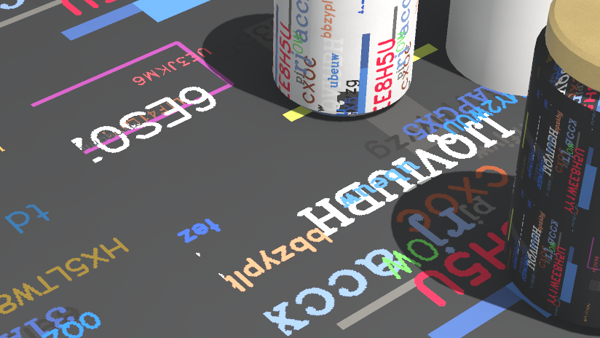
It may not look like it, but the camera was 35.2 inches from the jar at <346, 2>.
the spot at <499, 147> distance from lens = 37 inches
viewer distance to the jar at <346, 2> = 35.2 inches
